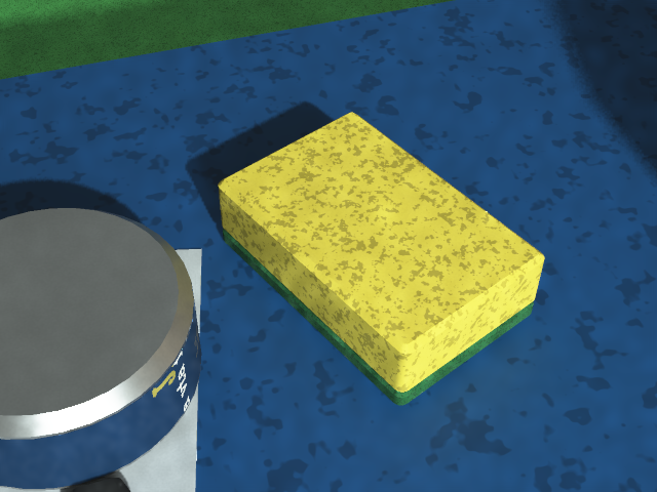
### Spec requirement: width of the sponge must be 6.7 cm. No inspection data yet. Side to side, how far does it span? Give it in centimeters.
6.4

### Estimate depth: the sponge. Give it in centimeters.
31.1

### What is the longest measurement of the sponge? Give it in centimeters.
9.6

